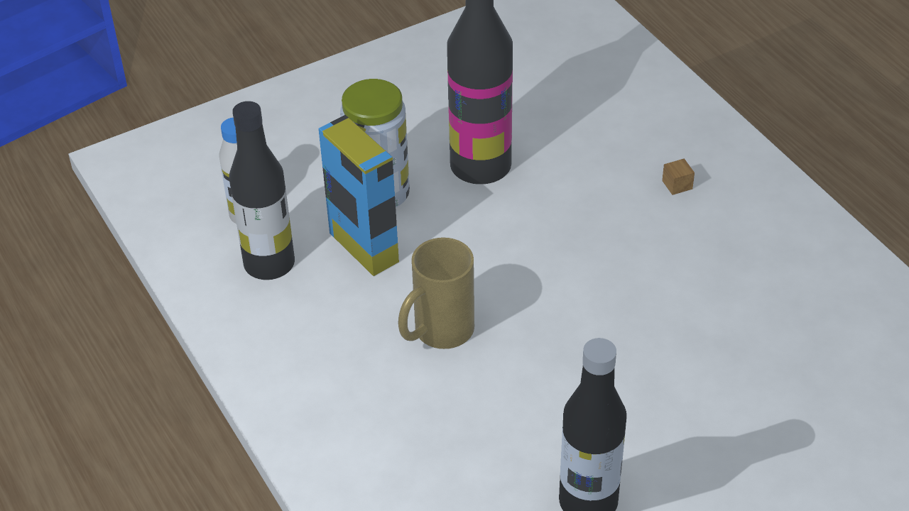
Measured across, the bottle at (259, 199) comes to 0.06 metres.
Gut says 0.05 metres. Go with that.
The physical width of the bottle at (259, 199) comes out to 0.06 metres.
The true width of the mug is 0.07 metres.
